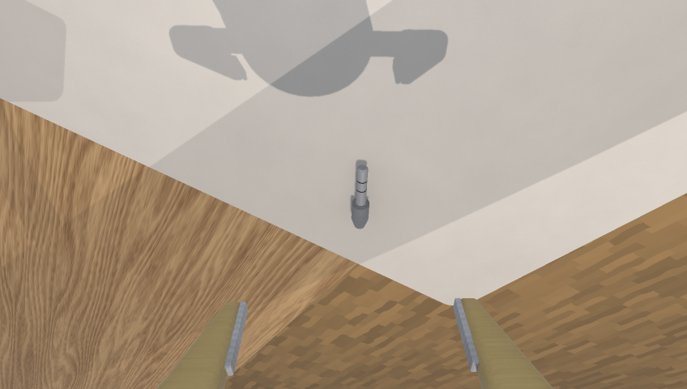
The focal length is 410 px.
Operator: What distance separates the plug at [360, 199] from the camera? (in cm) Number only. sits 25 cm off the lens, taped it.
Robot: 25
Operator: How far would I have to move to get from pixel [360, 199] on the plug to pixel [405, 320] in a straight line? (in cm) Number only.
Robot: 165.2
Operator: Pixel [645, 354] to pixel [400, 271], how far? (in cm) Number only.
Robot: 215.9
